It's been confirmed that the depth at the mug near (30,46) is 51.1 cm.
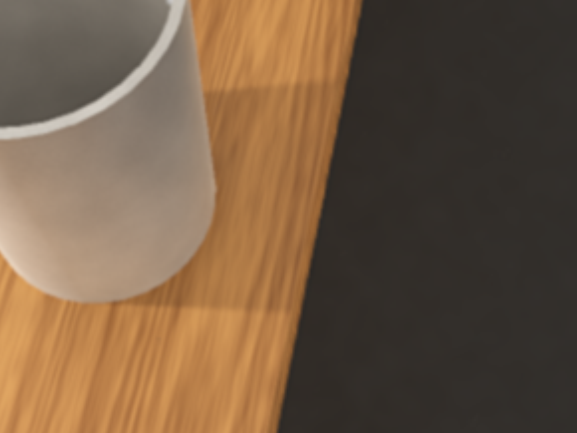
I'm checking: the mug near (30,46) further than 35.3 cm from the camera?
Yep.

